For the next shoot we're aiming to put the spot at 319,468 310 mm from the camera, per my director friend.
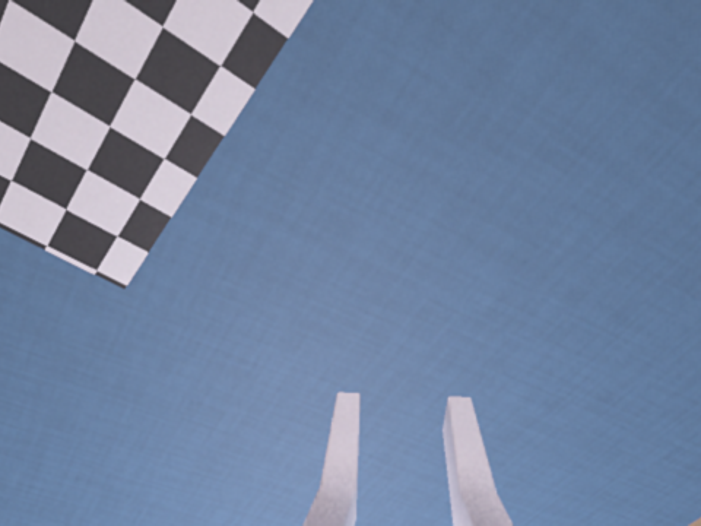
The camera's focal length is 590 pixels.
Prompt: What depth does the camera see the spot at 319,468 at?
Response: 340 mm

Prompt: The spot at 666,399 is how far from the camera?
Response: 308 mm

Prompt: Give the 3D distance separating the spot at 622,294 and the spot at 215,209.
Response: 184 mm

